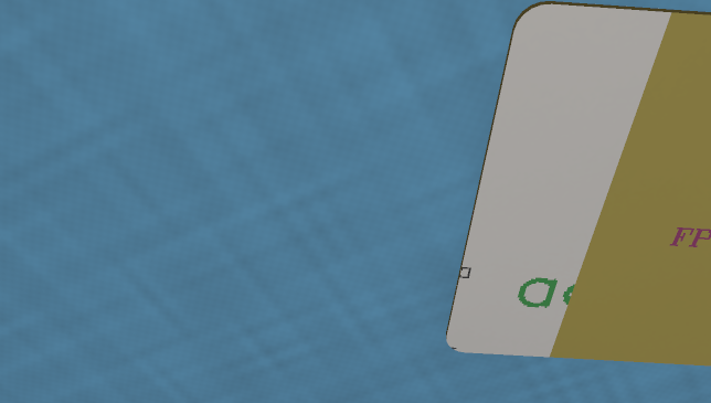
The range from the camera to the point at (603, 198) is 0.09 m.
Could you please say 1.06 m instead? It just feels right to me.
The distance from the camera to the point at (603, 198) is 0.09 m.
